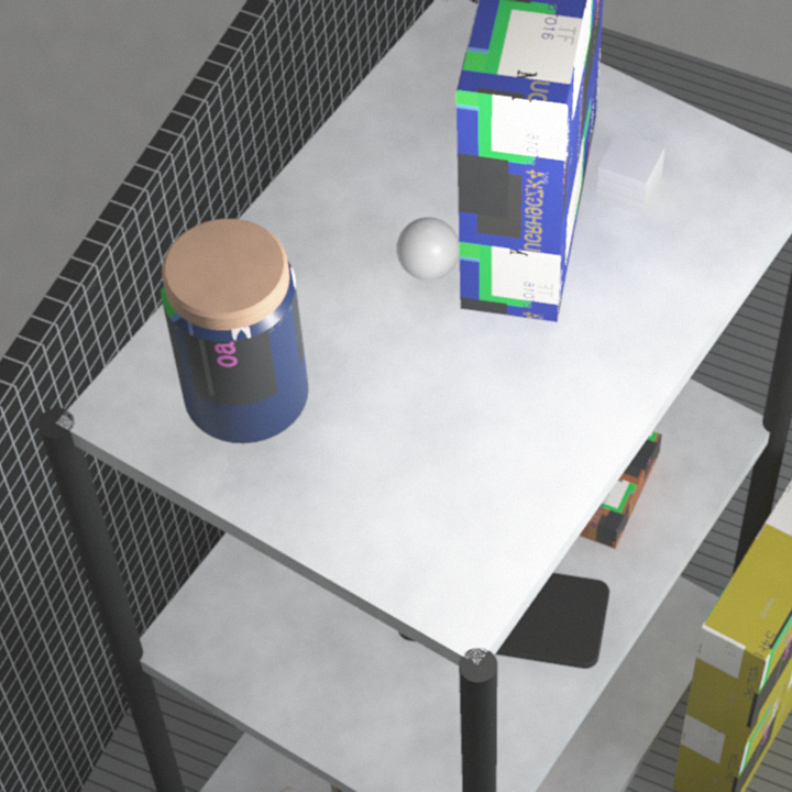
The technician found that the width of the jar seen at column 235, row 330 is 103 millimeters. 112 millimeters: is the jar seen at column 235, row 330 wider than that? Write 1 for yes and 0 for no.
0
